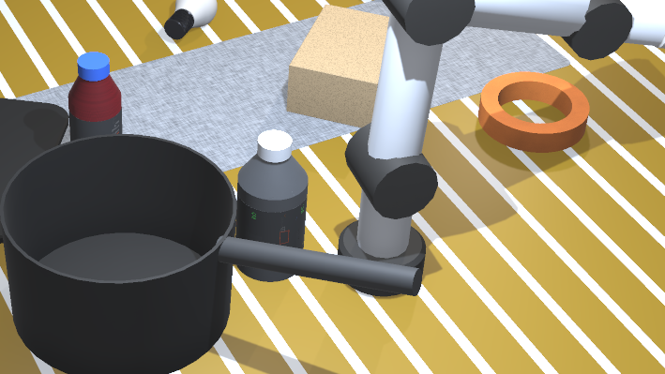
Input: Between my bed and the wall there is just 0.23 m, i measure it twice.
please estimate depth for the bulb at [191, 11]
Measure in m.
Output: 1.66 m
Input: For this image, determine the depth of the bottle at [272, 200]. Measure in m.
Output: 1.31 m
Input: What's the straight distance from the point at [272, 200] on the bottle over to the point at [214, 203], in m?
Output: 0.06 m
